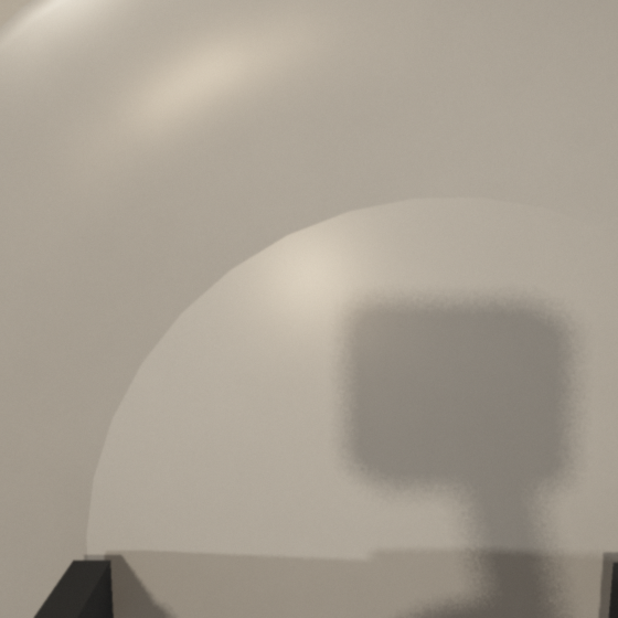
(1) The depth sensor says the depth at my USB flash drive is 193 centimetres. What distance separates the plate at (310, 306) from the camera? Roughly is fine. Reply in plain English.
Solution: The z-distance from the camera to the plate at (310, 306) is 12 centimetres.
